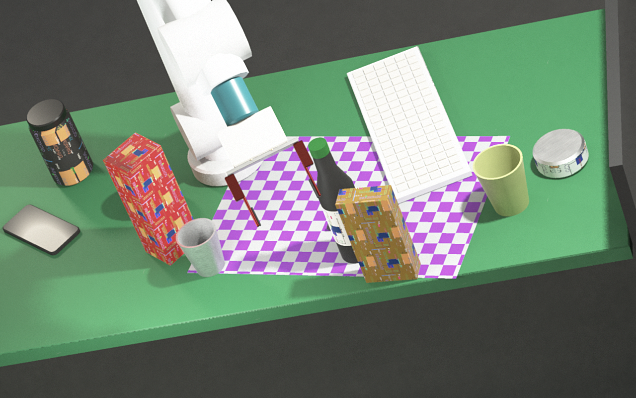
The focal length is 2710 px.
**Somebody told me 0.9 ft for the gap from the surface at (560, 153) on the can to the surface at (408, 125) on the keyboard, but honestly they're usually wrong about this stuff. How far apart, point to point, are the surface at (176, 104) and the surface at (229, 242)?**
0.8 ft

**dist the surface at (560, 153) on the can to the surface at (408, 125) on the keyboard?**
1 ft

